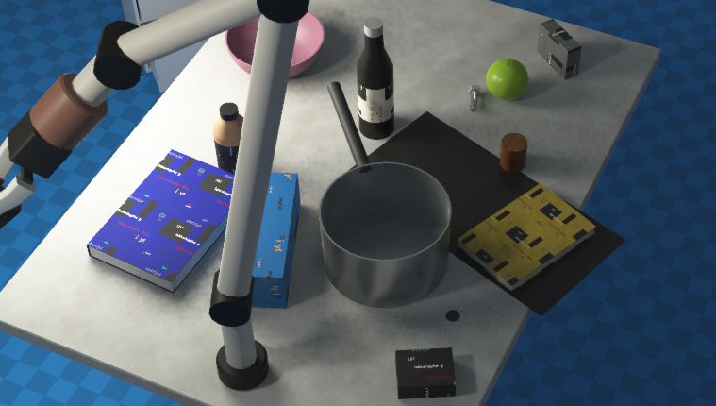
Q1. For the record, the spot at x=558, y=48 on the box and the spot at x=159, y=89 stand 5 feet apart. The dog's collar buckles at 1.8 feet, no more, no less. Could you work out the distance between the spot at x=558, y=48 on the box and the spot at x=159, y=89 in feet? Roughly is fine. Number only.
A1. 5

